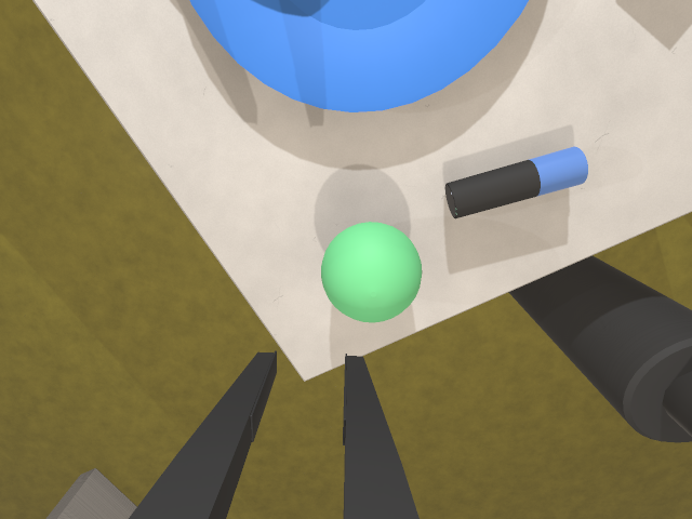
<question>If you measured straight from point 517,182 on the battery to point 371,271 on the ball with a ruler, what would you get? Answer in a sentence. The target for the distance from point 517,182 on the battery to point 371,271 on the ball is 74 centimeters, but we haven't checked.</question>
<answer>They're about 9.3 centimeters apart.</answer>
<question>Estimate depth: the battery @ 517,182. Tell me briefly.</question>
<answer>18.9 centimeters, roughly.</answer>
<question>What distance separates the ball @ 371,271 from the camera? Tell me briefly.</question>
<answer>Roughly 17.3 centimeters.</answer>
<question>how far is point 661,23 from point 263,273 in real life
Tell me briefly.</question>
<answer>roughly 25.5 centimeters</answer>
